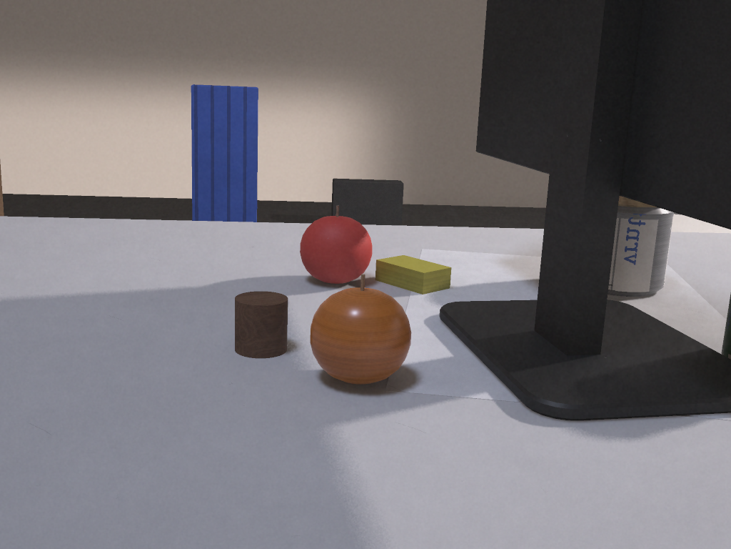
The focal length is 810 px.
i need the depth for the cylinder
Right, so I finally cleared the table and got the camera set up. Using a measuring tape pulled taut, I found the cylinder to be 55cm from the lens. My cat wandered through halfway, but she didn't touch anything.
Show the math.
Distance = 55.0 cm (from the question)
So the depth is 55.0 cm.
